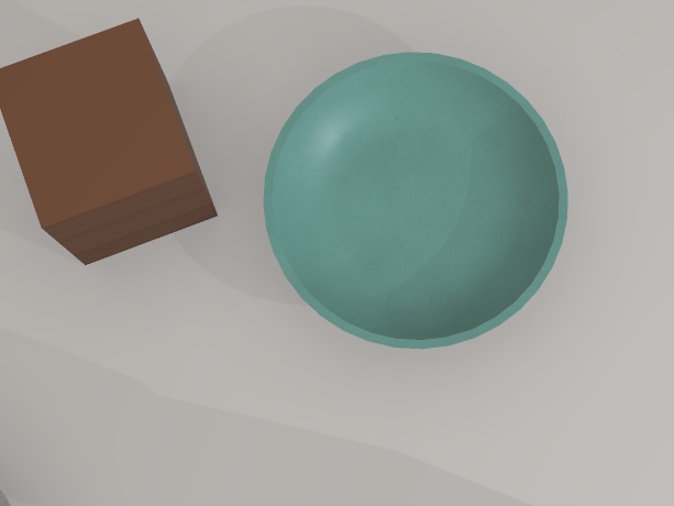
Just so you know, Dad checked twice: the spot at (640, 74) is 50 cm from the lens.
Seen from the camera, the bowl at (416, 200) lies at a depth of 48.7 cm.
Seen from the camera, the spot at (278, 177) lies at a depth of 47.4 cm.
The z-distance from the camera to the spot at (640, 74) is 50 cm.
